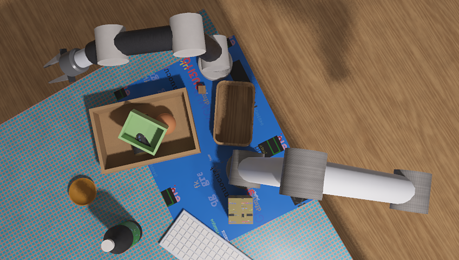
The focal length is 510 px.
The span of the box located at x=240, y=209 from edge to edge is 0.2 ft.
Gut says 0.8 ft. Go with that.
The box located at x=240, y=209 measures 0.2 ft across.
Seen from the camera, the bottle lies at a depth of 4.5 ft.
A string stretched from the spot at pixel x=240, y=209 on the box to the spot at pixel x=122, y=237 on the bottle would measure 1.1 ft.
